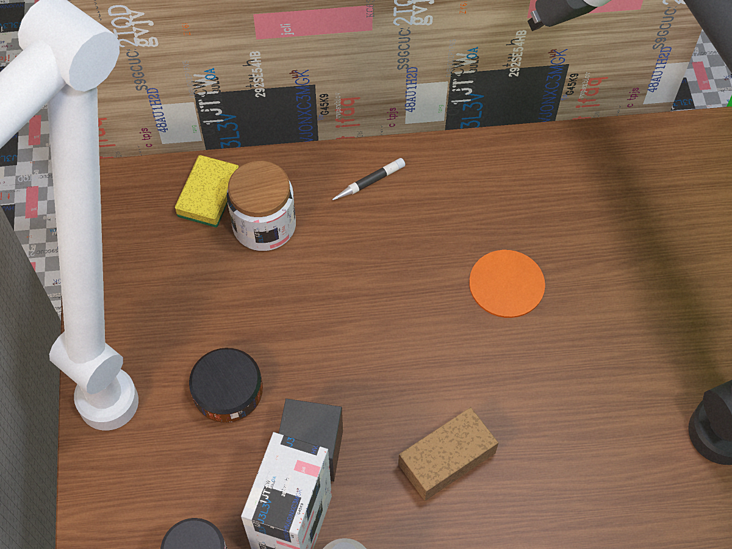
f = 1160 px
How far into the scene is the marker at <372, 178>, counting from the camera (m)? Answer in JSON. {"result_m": 1.523}
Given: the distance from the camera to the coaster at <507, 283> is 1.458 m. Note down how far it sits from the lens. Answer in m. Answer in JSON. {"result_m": 1.458}
